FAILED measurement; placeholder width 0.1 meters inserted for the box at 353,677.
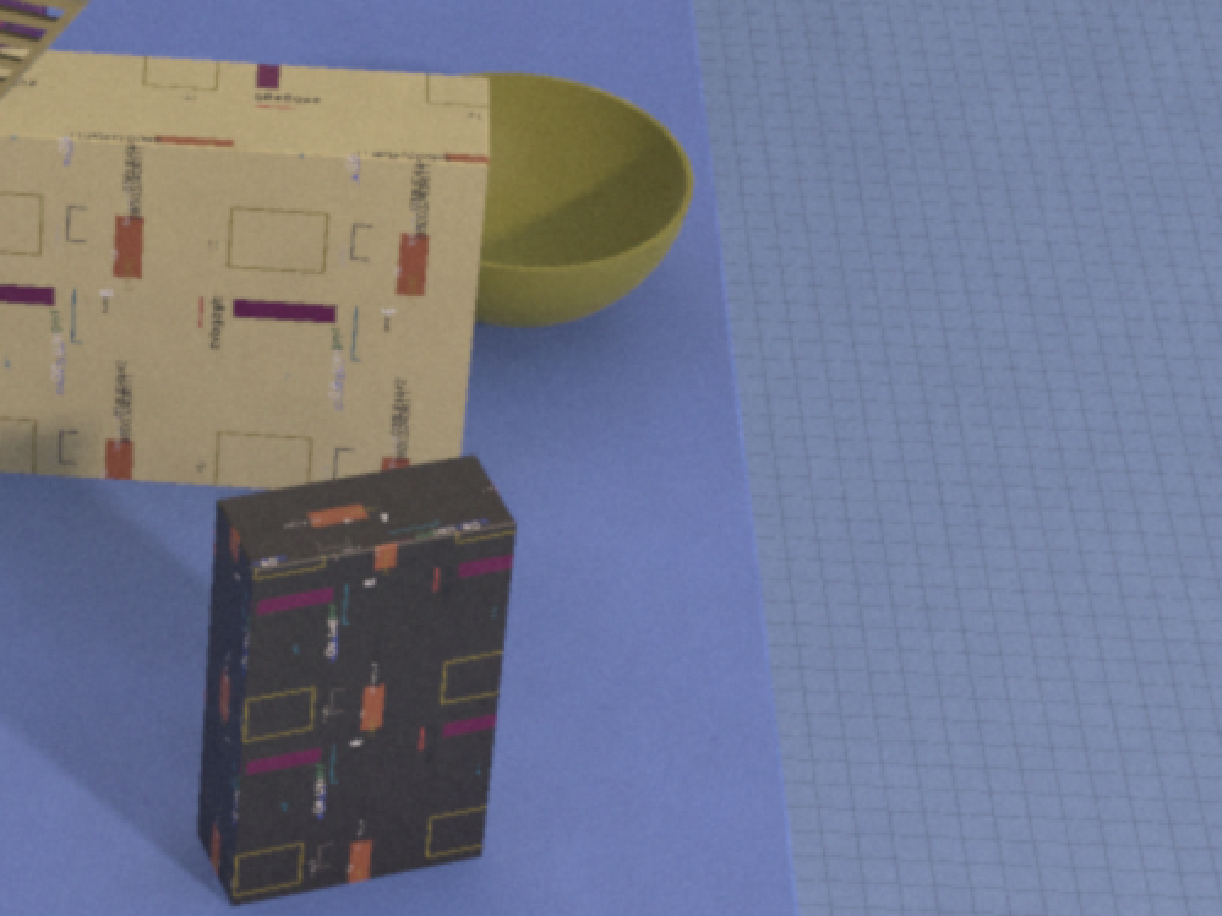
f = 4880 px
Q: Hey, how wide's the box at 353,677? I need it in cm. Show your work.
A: Distance ≈ 175.5 cm
Endpoints: (206, 671), (499, 688)
Span in pixels = √((499 - 206)² + (688 - 671)²) = 293 px
True span = distance · span in pixels / focal length = 175.5 · 293 / 4880 = 10.5 cm
